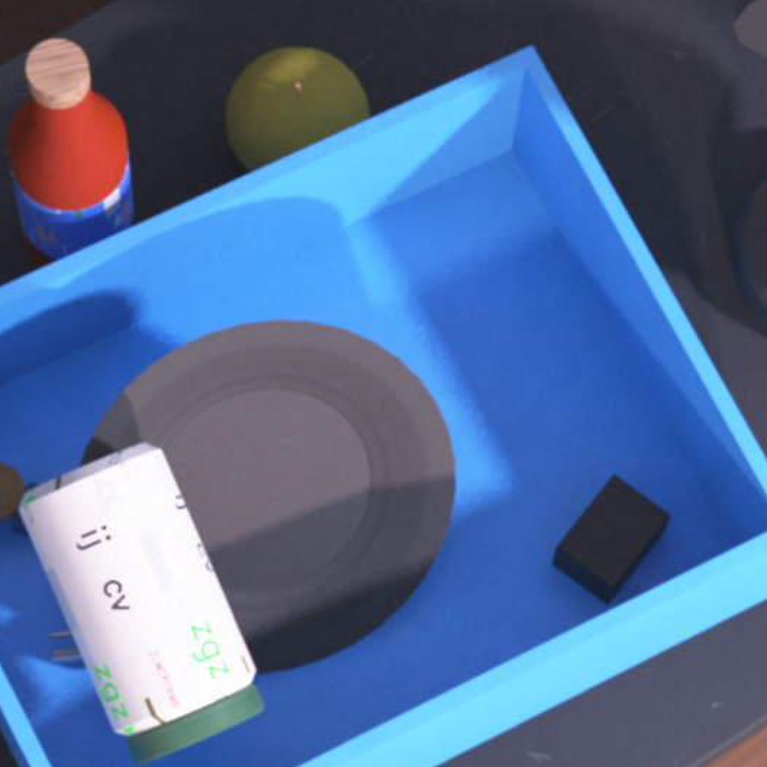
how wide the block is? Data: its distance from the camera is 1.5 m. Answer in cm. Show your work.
Distance: about 150.0 cm, as given
Opposite edges: (581, 516), (640, 562)
Size in pixels = sqrt((640 - 581)^2 + (562 - 516)^2) = 75 px
Focal length: about 3700 px
Real size = distance * size in pixels / focal length = 150.0 * 75 / 3700 = 3.0 cm
